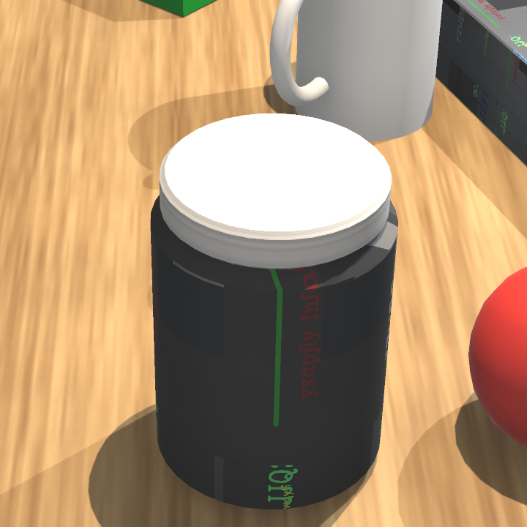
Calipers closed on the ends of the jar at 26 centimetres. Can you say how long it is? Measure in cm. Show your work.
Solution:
Physical size = 26.0 cm, as given
No estimate is needed, so the answer is 26.0 cm.
